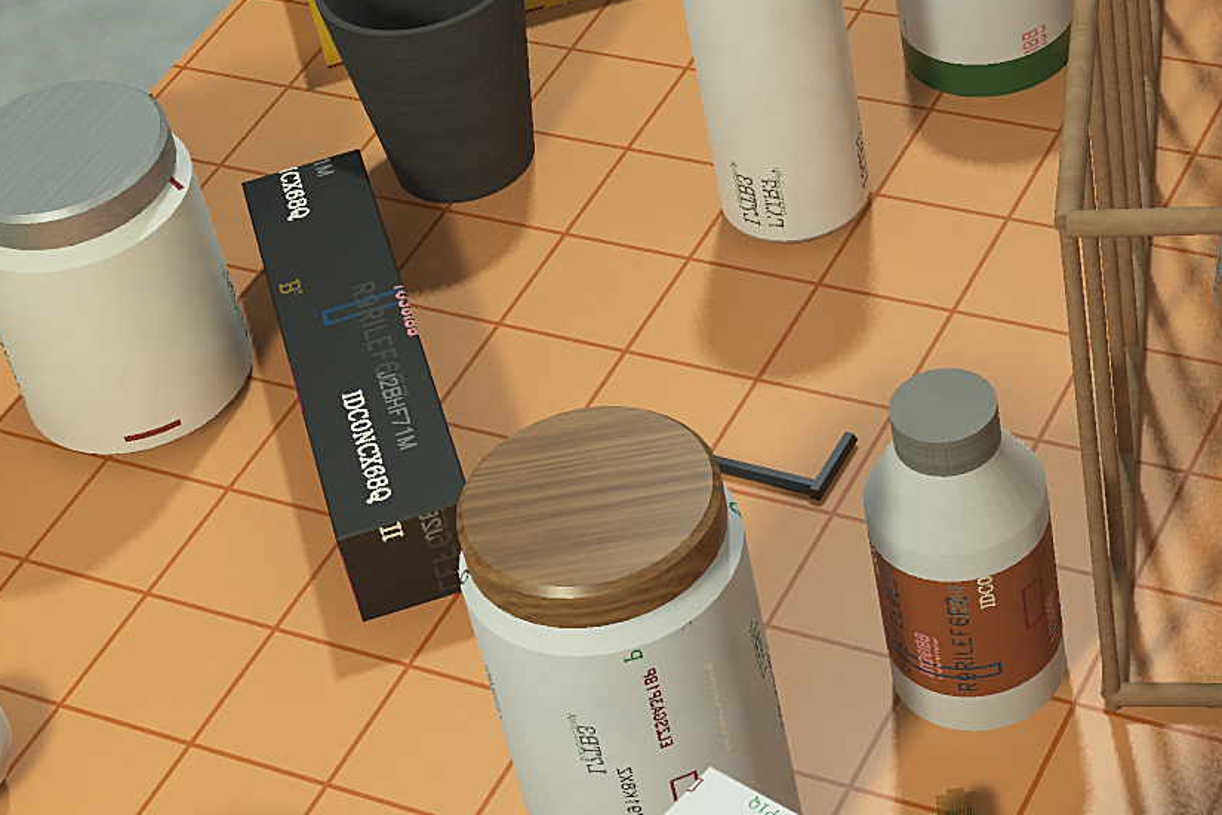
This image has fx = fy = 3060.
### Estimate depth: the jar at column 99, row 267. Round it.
About 99 cm from the camera.

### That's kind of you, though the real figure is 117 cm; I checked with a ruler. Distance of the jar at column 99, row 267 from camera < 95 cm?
no

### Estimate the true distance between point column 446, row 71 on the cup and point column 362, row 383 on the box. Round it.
I get 16 cm.

